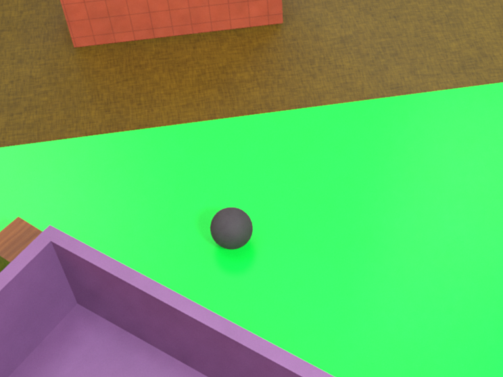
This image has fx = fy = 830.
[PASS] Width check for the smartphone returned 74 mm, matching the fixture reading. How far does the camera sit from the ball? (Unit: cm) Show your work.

Actual size ~ 3.0 cm
Edges: (210, 228), (252, 228)
Size in pixels = 252 - 210 = 42 px
Depth = focal length * actual size / size in pixels = 830 * 3.0 / 42 = 59.3 cm
